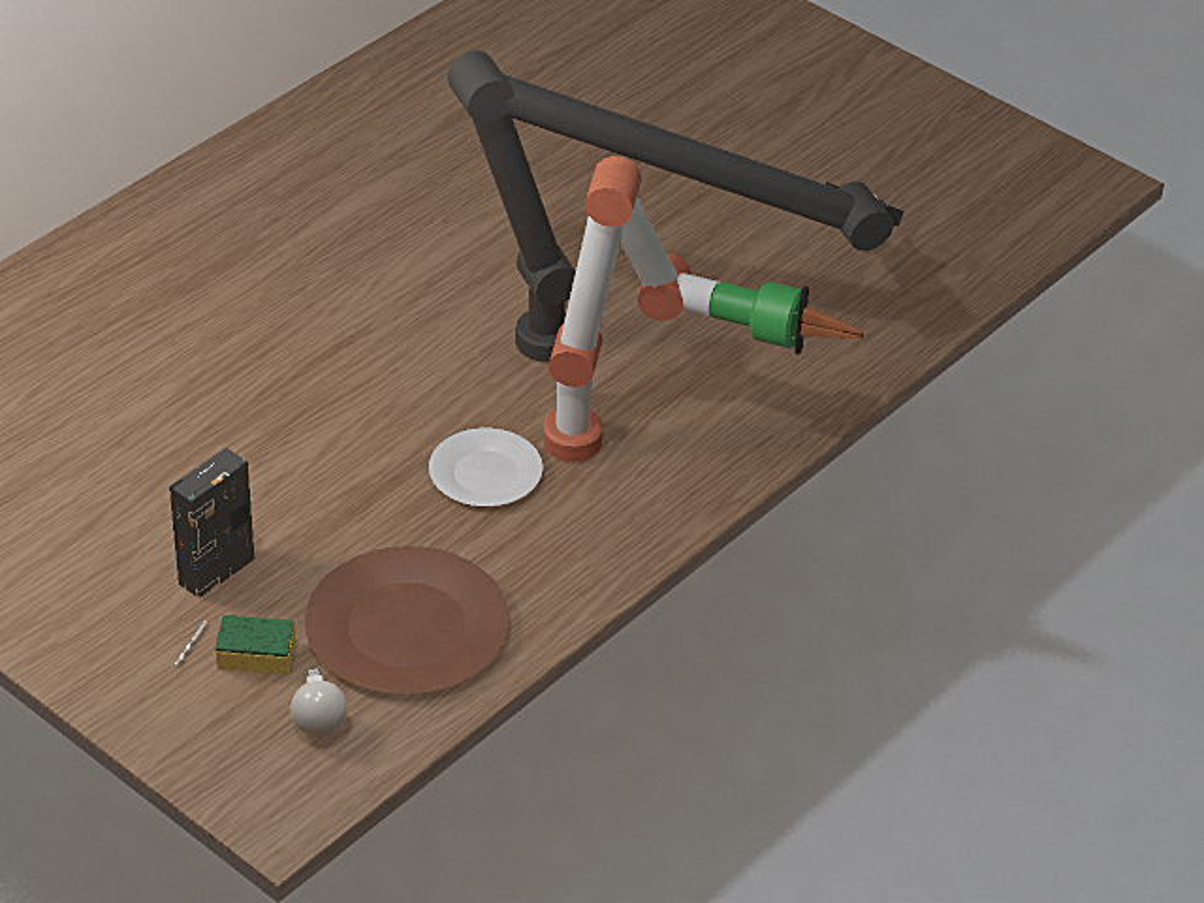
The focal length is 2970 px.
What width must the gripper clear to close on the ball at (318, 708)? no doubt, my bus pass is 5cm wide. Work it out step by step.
Depth ≈ 346.4 cm
Endpoints: (292, 709), (347, 709)
Size in pixels = 347 - 292 = 55 px
Physical size = depth * size in pixels / focal length = 346.4 * 55 / 2970 = 6.4 cm
